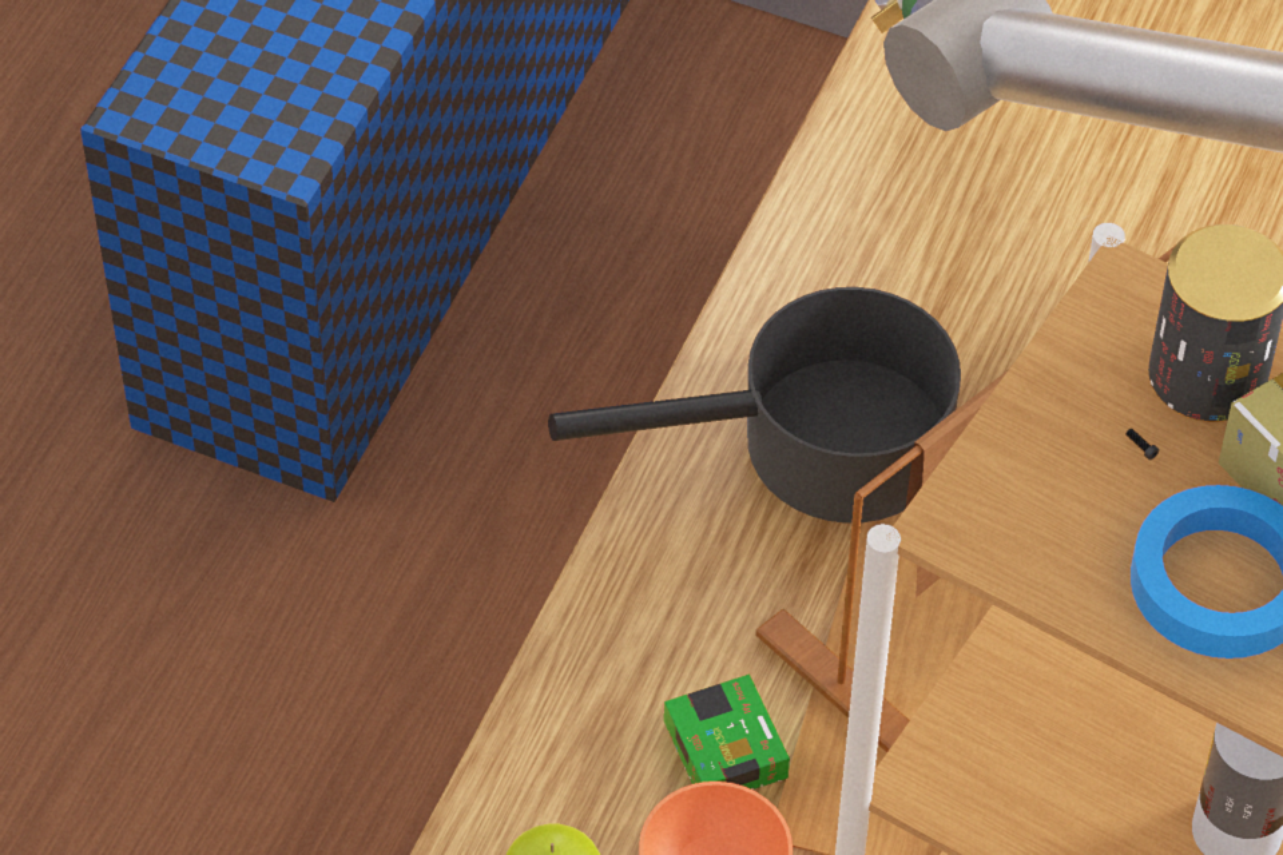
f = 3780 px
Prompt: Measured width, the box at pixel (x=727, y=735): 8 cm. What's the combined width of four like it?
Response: 32 cm.

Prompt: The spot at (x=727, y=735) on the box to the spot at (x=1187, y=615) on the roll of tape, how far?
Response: Approximately 75 cm.

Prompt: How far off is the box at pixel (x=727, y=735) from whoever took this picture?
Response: Approximately 301 cm.

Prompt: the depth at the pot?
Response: Approximately 325 cm.

